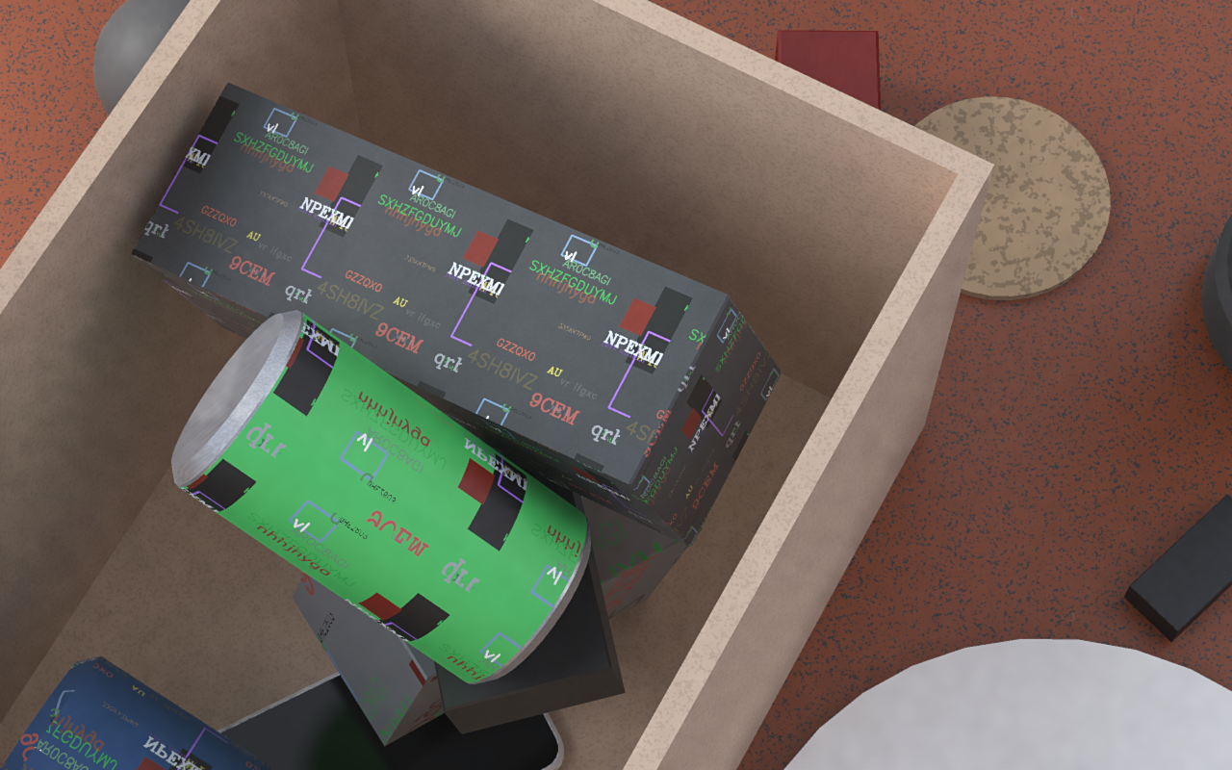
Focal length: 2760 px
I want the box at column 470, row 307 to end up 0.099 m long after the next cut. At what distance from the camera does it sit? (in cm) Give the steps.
True size ≈ 21.0 cm
Edges: (177, 171), (746, 438)
Apparent size = √((746 - 177)² + (438 - 171)²) = 629 px
Distance = focal length × true size / apparent size = 2760 × 21.0 / 629 = 92.1 cm
